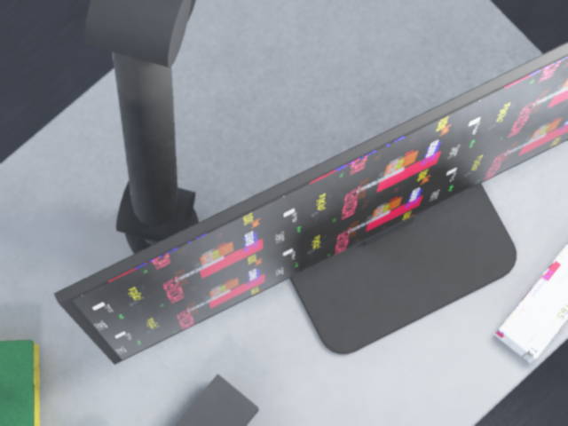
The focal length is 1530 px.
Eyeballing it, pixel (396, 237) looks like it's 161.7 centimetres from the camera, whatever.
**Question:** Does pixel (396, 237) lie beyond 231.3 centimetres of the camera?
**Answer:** no

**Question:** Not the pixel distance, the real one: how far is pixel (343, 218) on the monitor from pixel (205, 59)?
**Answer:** Looks like 38.1 centimetres.

